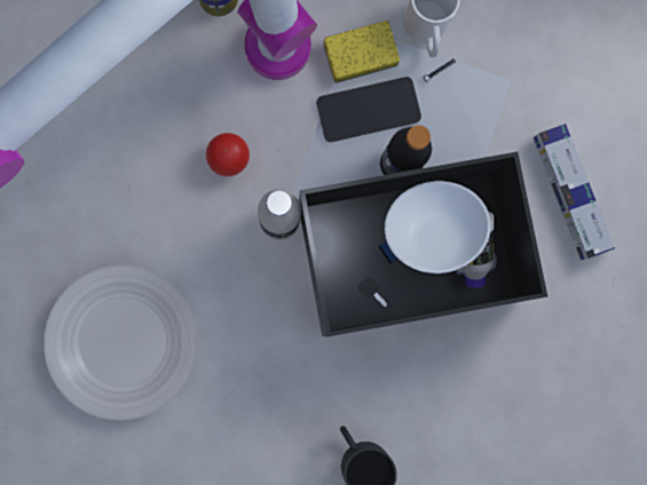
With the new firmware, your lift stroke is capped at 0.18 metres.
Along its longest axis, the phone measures 0.15 metres.
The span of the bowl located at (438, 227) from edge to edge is 0.14 metres.
